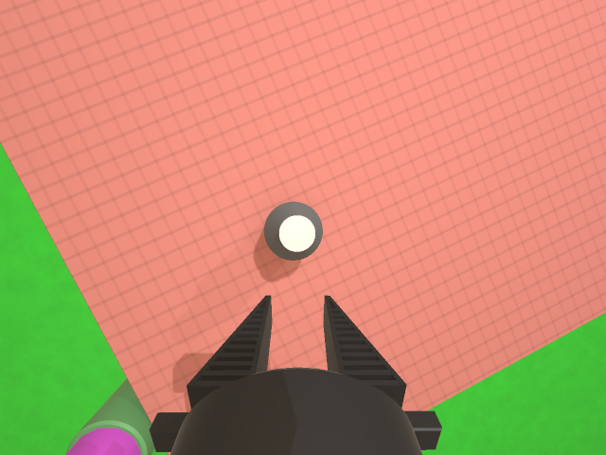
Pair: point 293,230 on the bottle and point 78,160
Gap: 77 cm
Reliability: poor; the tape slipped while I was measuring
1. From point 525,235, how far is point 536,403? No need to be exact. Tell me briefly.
About 131 cm, straight-line.
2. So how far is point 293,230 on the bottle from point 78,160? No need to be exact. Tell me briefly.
Somewhere around 29 cm.
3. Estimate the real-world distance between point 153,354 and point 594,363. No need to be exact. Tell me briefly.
My estimate is 178 cm.
